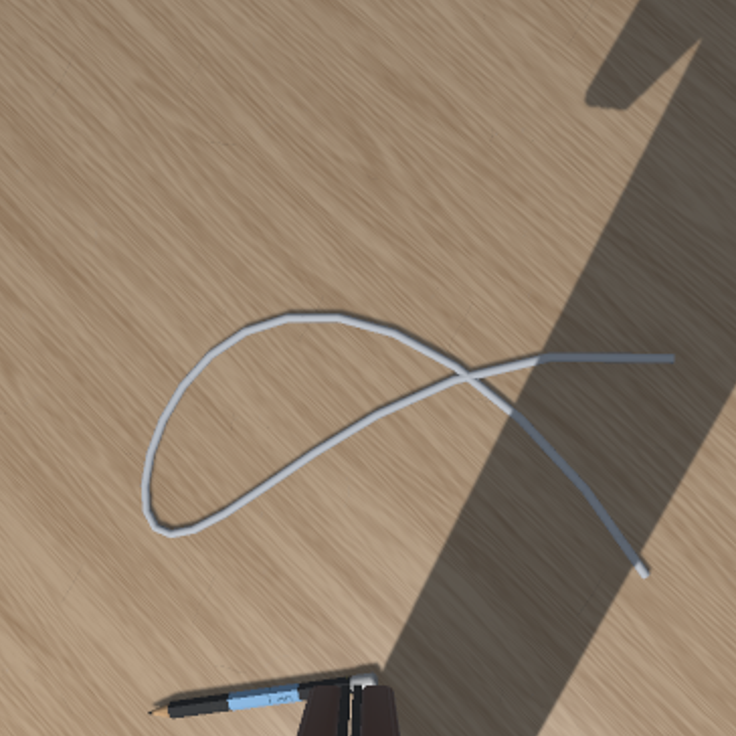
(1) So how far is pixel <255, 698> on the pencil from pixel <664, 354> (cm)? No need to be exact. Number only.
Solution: 23
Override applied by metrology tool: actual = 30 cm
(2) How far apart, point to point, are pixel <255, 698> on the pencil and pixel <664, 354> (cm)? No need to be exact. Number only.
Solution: 30
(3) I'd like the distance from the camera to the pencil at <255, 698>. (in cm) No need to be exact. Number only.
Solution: 51
